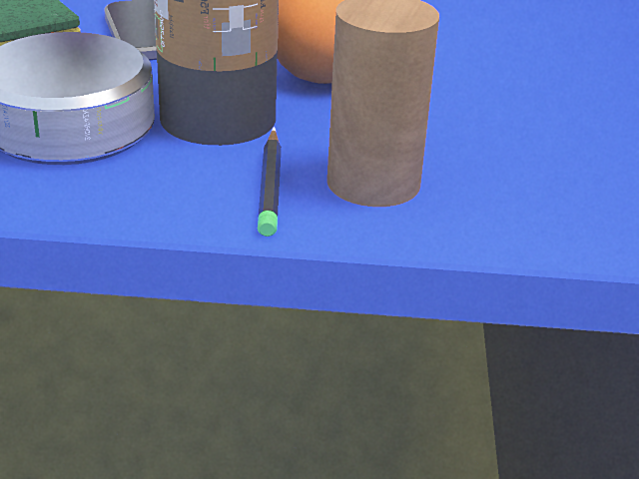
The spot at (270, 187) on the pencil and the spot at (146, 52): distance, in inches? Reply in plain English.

Around 6.5 in, point to point.

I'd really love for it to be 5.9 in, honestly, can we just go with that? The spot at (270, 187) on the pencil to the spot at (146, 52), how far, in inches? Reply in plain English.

Just about 6.5 in.

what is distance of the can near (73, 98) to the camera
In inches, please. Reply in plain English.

18.7 in from the camera.

